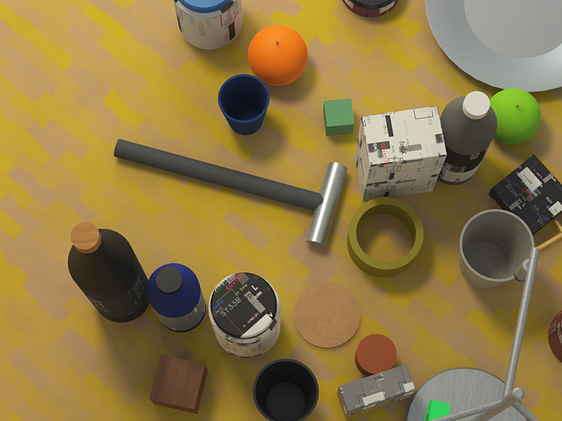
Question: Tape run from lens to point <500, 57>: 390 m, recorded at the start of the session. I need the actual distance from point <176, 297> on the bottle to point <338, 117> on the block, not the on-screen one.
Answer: 0.35 m or so.

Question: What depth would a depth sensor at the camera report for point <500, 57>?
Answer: I think there's been a mix-up: it looks like 1.65 m, not 390 m.

